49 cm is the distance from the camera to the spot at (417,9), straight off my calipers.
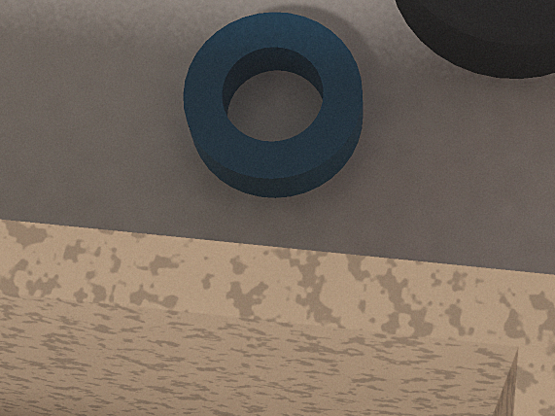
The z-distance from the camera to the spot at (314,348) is 27.6 cm.
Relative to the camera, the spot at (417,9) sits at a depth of 49 cm.
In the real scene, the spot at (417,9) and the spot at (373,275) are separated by 24.2 cm, point to point.
